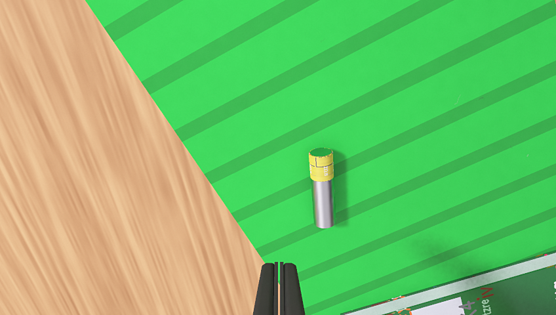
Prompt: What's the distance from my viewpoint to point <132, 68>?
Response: The depth of point <132, 68> is 21.3 cm.

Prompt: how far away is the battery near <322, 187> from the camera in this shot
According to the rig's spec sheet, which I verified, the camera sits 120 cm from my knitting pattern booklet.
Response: The camera depth at the battery near <322, 187> is 23 cm.

